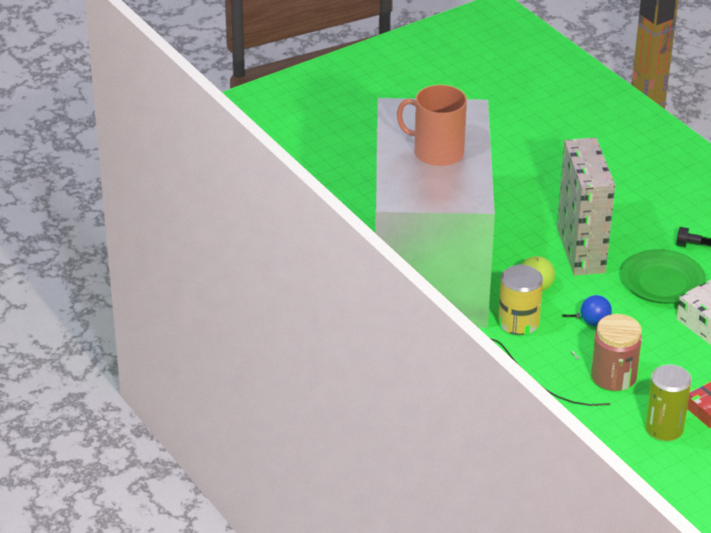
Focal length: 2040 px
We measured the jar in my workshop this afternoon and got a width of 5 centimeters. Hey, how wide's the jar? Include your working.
True size: about 5.0 cm (your figure)
So the width is 5.0 cm.
